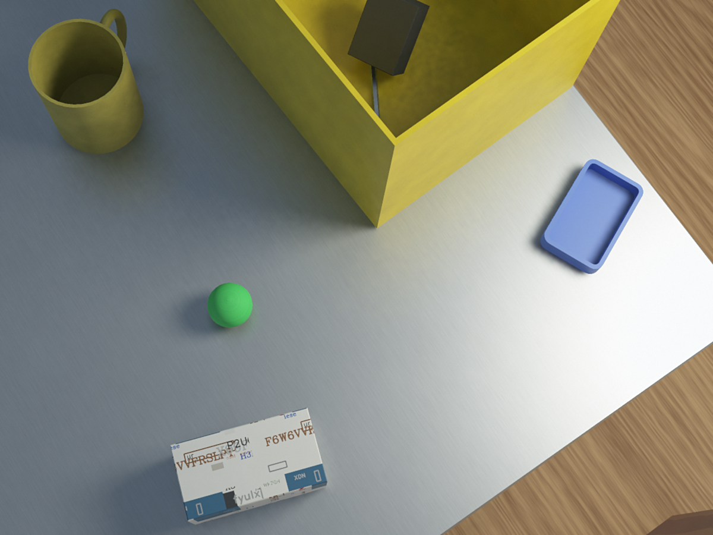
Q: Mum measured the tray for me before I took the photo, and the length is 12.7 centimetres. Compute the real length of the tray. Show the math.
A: Physical span = 12.7 cm (given)
There's nothing to calculate: the length is 12.7 cm.
